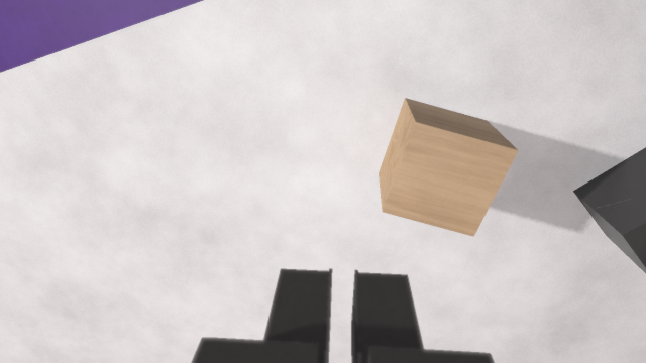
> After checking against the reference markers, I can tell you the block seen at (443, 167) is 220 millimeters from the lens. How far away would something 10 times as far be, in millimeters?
That comes to 2200 millimeters.
